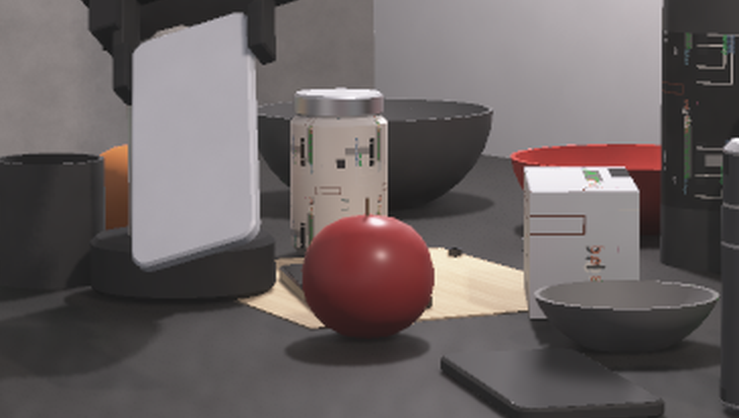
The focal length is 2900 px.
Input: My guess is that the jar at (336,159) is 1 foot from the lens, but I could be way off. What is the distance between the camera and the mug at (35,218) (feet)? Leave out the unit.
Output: 6
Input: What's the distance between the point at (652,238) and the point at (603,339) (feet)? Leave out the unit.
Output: 1.5
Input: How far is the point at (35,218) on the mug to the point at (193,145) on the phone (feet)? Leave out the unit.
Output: 1.2
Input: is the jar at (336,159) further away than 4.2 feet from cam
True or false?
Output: true
